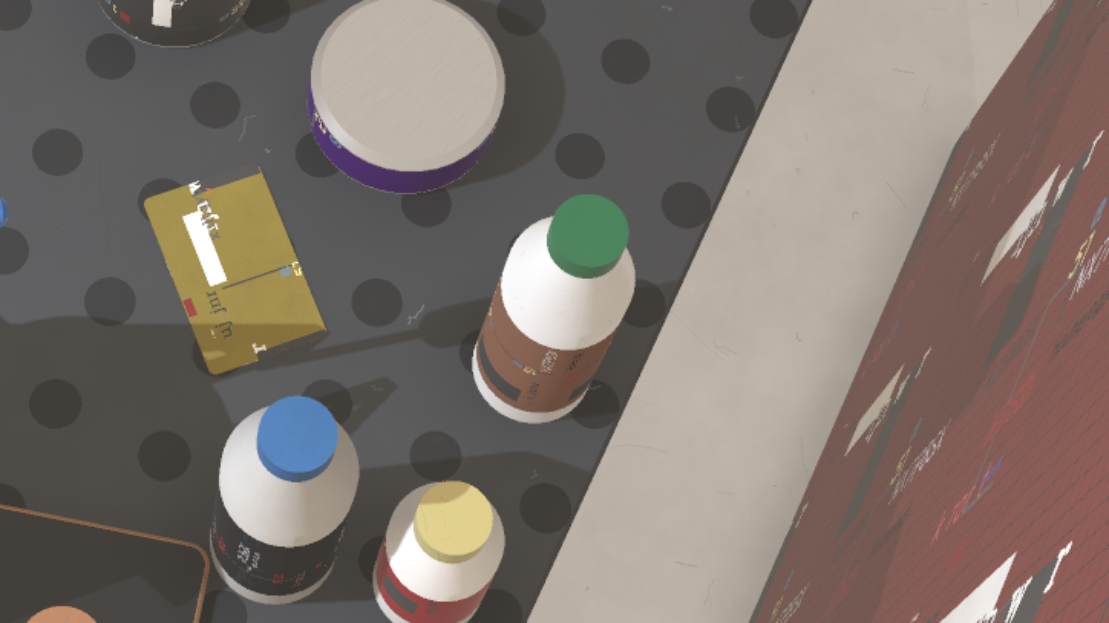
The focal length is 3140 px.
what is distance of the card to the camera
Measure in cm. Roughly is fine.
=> 136 cm
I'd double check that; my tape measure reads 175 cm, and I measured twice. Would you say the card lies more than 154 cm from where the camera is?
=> yep
